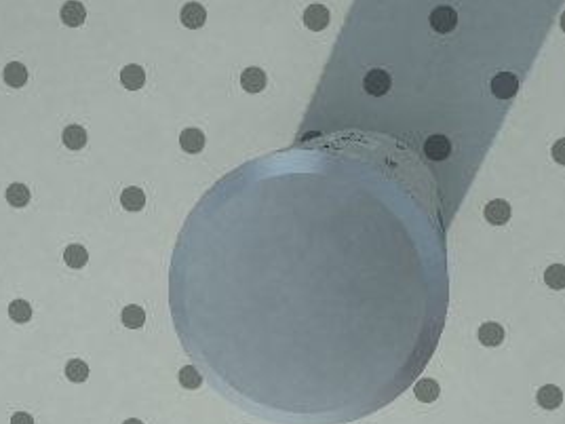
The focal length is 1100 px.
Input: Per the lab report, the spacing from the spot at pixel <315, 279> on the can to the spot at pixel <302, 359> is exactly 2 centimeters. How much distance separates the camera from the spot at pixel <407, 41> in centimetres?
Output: 42.6
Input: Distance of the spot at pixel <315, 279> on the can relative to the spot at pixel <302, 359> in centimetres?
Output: 2
